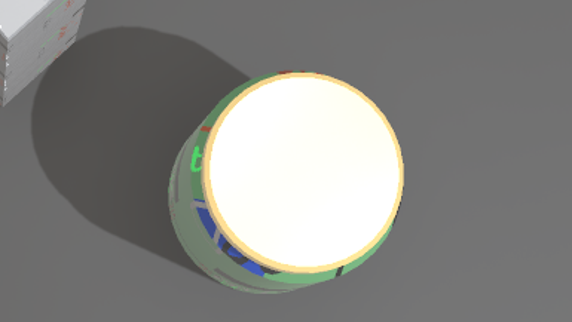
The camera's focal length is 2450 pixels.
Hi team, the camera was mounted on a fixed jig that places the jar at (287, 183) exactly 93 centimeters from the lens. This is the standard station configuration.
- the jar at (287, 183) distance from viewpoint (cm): 93
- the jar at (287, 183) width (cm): 8.2
